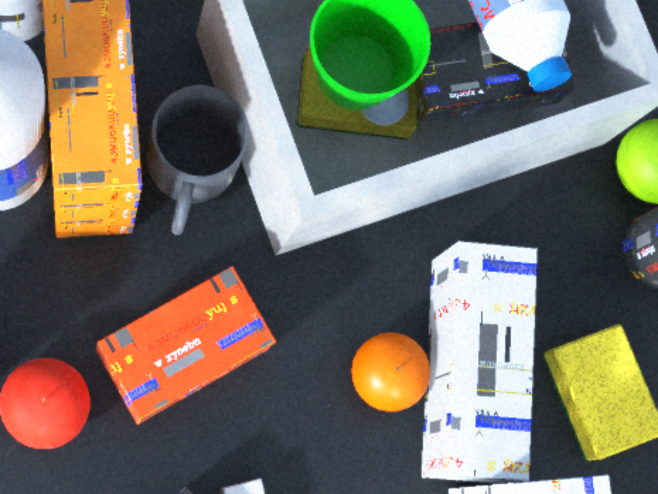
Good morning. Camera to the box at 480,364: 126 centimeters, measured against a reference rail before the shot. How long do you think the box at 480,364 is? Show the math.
Distance from the camera = 126.0 cm (given)
Opposite edges: (474, 480), (486, 243)
Apparent size = √((486 - 474)² + (480 - 243)²) = 237 px
Focal length ≈ 1650 px
Actual size = distance from the camera · apparent size / focal length = 126.0 · 237 / 1650 = 18.1 cm
